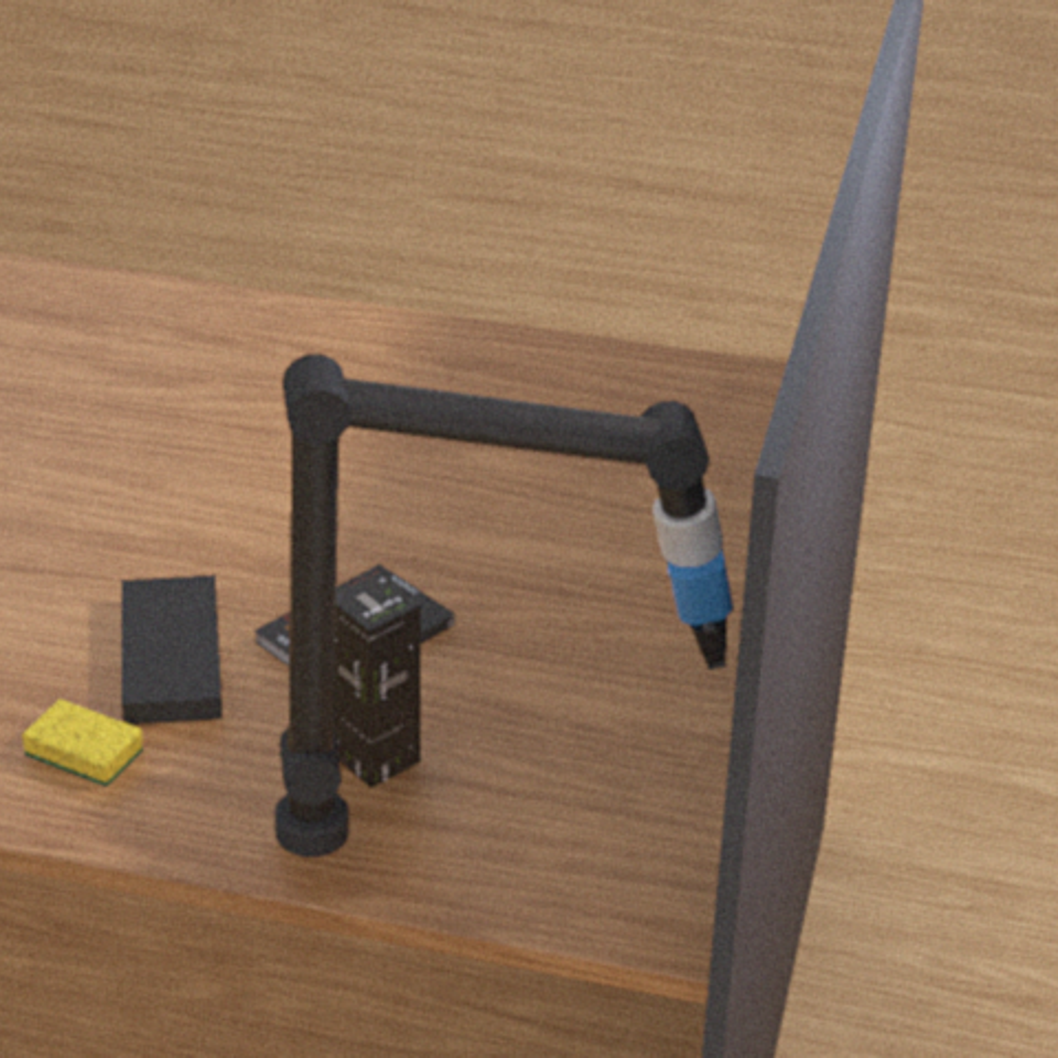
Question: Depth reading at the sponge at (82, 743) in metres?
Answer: 2.63 m.

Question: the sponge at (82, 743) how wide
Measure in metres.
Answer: 0.07 m.

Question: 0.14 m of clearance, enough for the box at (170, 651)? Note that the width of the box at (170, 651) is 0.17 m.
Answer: No.

